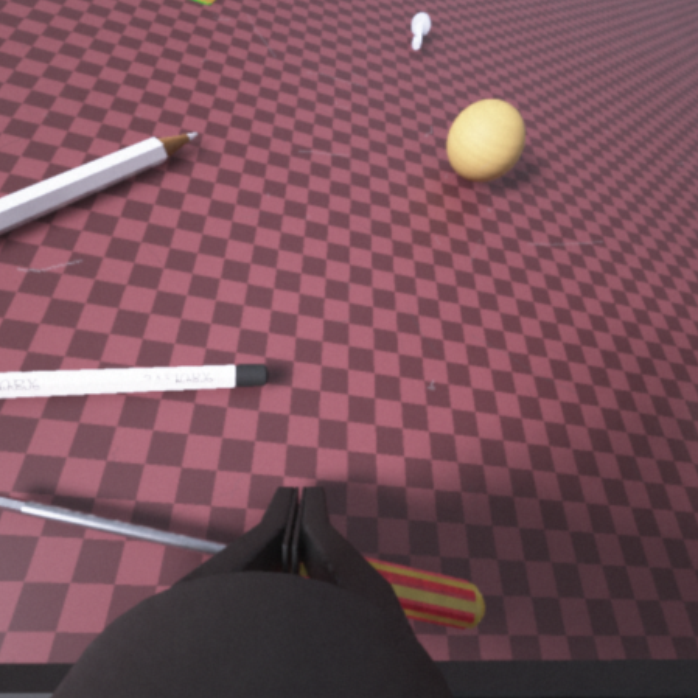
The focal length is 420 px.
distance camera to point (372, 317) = 18.9 cm.
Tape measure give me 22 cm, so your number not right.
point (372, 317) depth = 22 cm.
